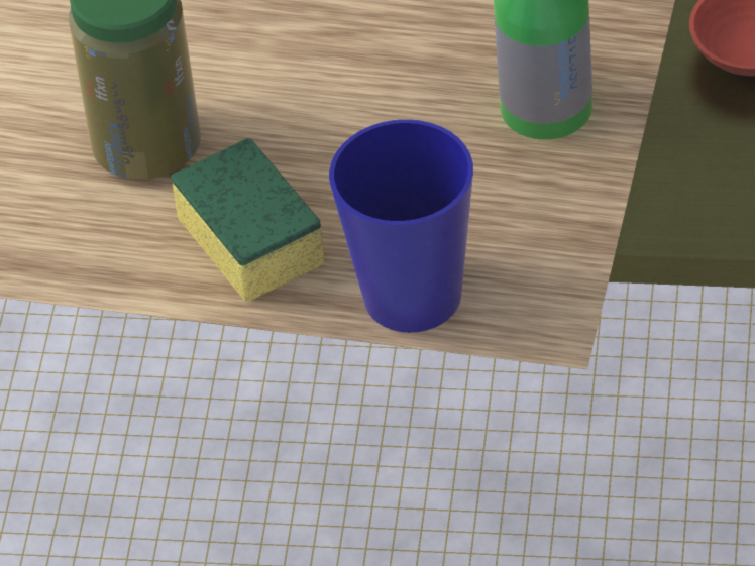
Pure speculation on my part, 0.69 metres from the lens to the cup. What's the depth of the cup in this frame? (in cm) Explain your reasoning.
True size ≈ 7.6 cm
Endpoints: (347, 242), (470, 207)
Apparent size = √((470 - 347)² + (242 - 207)²) = 128 px
Focal length ≈ 3740 px
Distance from the camera = focal length · true size / apparent size = 3740 · 7.6 / 128 = 222.1 cm
